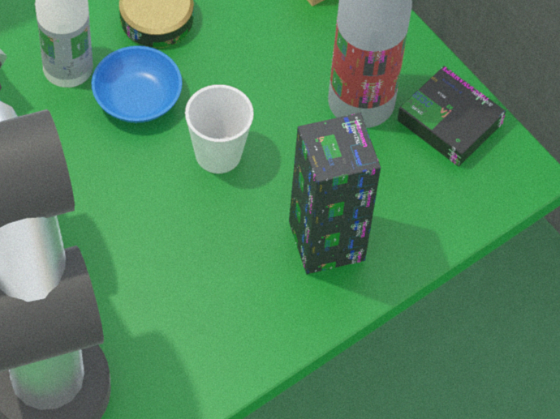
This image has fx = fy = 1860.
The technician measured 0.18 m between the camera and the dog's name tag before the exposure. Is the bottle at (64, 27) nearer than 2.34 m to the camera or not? Yes
